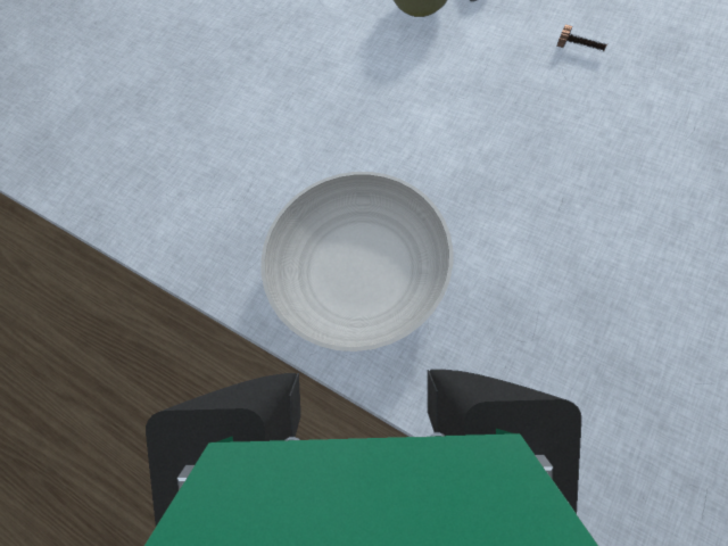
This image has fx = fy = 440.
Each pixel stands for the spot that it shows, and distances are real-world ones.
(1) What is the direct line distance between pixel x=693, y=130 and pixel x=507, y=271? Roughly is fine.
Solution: 21 centimetres.
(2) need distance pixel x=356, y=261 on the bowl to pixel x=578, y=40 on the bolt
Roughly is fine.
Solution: 30 centimetres.
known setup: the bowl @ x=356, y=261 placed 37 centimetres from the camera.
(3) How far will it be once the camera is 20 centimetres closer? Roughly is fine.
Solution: 17 centimetres.
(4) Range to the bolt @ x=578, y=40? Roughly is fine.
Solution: 41 centimetres.
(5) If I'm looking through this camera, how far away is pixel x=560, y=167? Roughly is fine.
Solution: 38 centimetres.
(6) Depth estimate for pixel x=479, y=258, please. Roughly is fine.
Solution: 36 centimetres.
